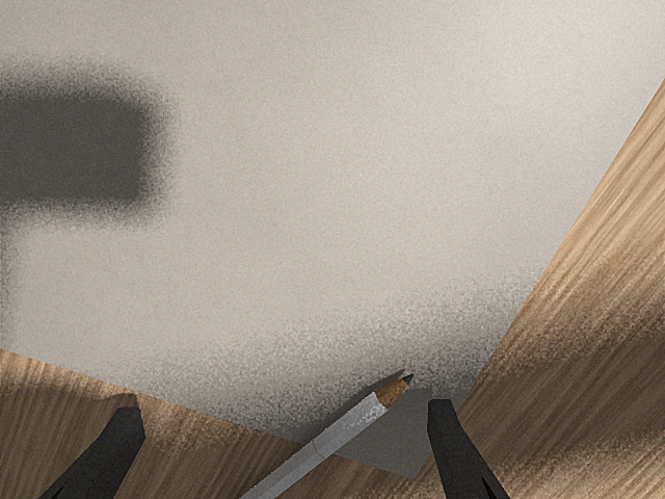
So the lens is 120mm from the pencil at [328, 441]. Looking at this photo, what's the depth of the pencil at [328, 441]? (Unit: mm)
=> 120mm
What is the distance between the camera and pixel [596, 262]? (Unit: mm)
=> around 109mm
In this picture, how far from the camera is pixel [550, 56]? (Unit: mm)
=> around 92mm
